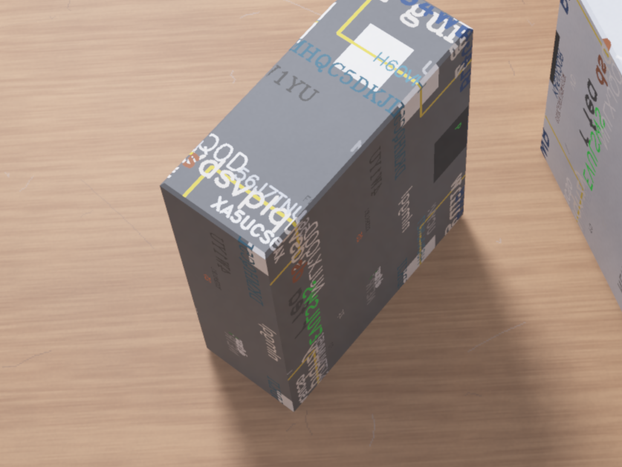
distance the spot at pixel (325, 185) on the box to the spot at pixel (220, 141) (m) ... 0.025
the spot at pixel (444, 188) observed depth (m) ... 0.382
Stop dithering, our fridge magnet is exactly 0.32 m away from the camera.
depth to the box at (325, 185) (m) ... 0.319
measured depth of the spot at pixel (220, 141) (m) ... 0.325
